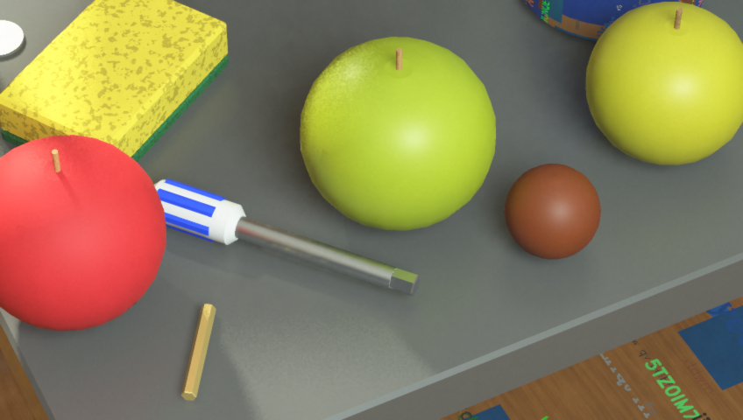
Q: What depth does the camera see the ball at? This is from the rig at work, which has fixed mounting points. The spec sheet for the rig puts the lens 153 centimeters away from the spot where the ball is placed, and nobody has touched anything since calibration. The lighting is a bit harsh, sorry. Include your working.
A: Depth = 153.0 cm (from the question)
There's nothing to calculate: the depth is 153.0 cm.
